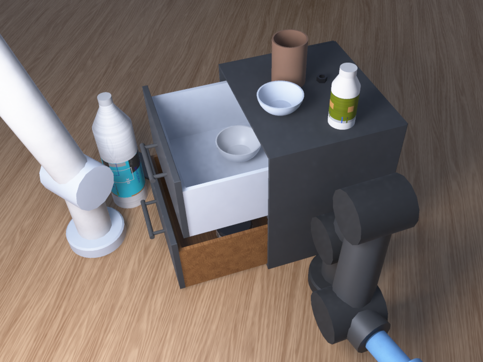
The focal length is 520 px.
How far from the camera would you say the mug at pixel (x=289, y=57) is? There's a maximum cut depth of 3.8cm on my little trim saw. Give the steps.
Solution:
True span ≈ 10.4 cm
Endpoints: (287, 81), (290, 29)
Span in the image = √((290 - 287)² + (81 - 29)²) = 52 px
Depth = focal length × true span / span in the image = 520 × 10.4 / 52 = 104.0 cm
